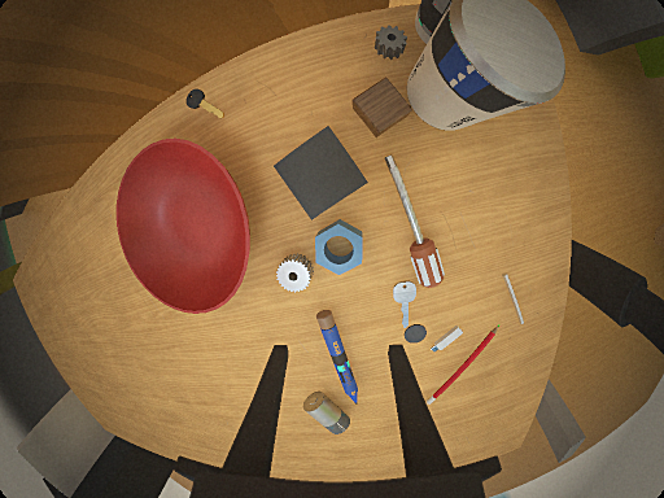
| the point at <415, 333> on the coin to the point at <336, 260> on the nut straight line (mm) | 118 |
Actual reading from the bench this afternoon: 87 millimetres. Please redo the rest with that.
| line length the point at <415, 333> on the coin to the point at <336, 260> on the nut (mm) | 87 |
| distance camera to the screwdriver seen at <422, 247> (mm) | 147 |
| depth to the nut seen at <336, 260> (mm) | 163 |
